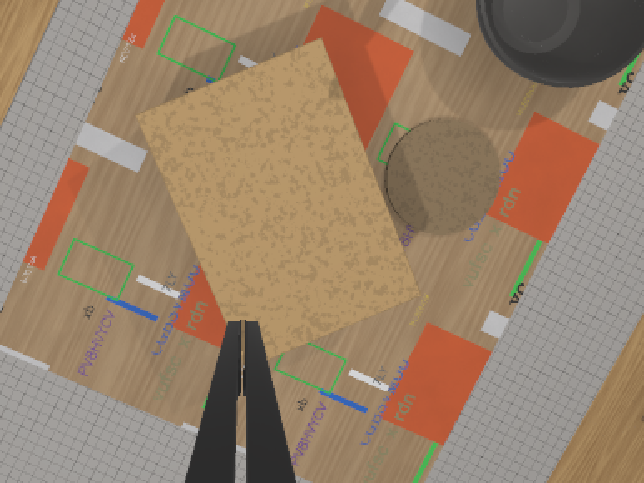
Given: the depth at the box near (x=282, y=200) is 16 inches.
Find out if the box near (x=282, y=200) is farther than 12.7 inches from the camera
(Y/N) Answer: Y.
